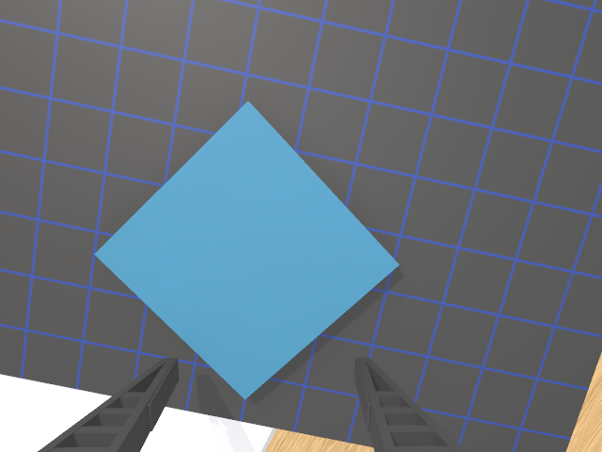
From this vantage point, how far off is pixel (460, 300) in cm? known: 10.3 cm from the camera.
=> In camera coordinates, pixel (460, 300) has a depth of 10.3 cm.
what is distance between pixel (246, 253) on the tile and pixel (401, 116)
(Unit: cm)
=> Straight-line distance, pixel (246, 253) on the tile to pixel (401, 116): 5.1 cm.
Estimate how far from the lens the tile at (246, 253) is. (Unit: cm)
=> Measured from the camera, the tile at (246, 253) is 9.7 cm away.
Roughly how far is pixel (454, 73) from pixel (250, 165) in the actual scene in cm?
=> Taking depth into account, pixel (454, 73) and pixel (250, 165) are 5.4 cm apart.
